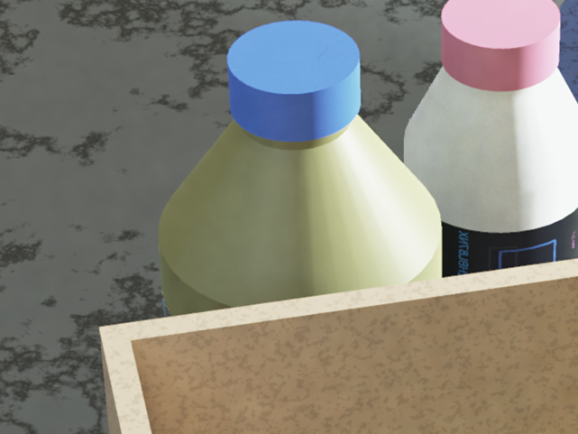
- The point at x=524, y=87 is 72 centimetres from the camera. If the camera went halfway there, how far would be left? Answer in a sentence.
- That would be 36 centimetres.
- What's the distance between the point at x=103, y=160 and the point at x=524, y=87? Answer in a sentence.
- Measured point to point, the point at x=103, y=160 and the point at x=524, y=87 are 141.6 centimetres apart.
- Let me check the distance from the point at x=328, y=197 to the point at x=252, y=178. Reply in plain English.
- Straight-line distance, the point at x=328, y=197 to the point at x=252, y=178: 1.9 centimetres.
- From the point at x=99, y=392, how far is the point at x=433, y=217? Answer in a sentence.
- A straight line from the point at x=99, y=392 to the point at x=433, y=217 would be 124 centimetres long.
